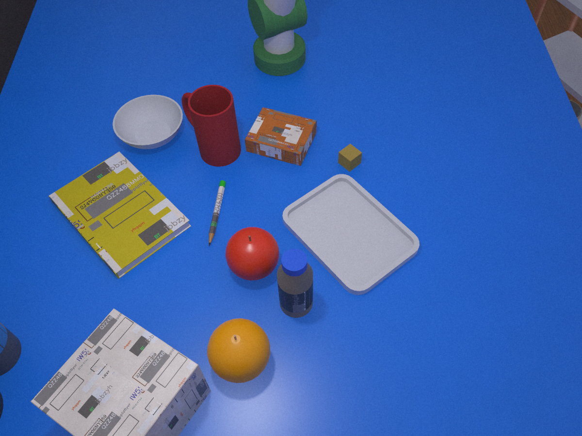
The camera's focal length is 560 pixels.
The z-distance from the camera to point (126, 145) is 90.3 centimeters.
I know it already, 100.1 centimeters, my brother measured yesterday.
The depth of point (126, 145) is 100.1 centimeters.
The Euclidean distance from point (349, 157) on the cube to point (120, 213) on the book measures 38.7 centimeters.
